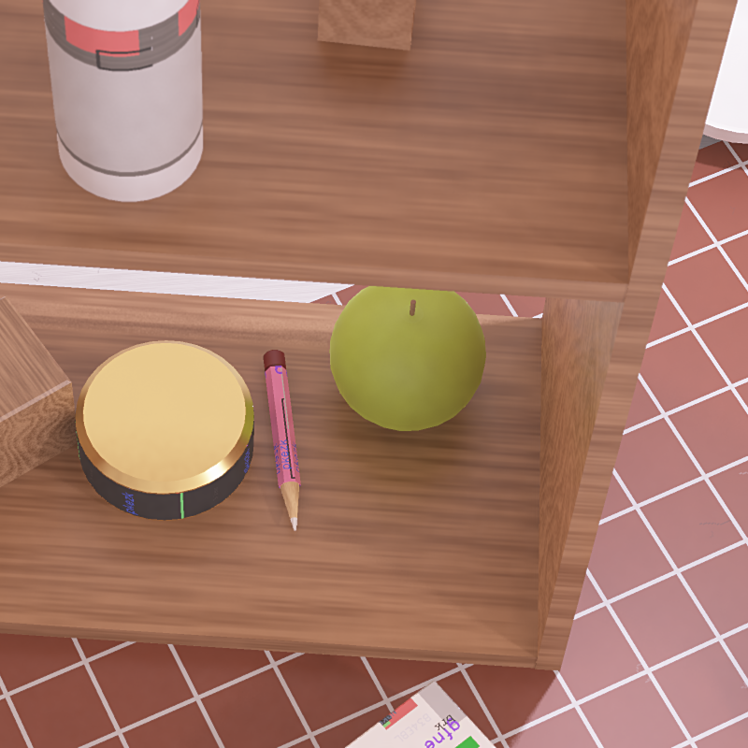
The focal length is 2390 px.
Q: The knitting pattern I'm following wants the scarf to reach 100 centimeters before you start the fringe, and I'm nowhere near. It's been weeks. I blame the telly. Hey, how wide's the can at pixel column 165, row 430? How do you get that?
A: Distance ~ 113.3 cm
Opposite edges: (76, 430), (253, 430)
Size in the image = 253 - 76 = 177 px
Actual size = distance * size in the image / focal length = 113.3 * 177 / 2390 = 8.4 cm
